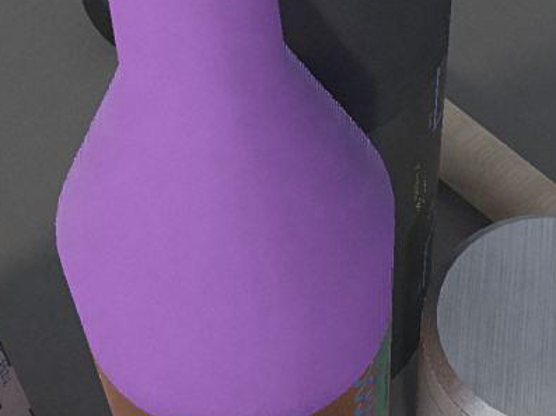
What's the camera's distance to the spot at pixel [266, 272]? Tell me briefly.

I'd estimate 291mm.

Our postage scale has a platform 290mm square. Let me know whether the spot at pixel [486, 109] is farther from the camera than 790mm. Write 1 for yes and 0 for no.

0

